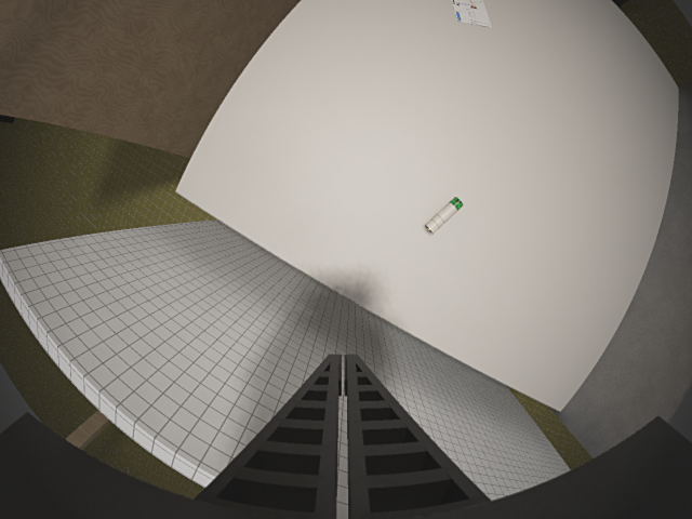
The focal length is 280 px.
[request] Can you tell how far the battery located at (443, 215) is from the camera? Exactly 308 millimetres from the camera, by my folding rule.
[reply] 308 millimetres
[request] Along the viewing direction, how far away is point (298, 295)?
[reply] 432 millimetres
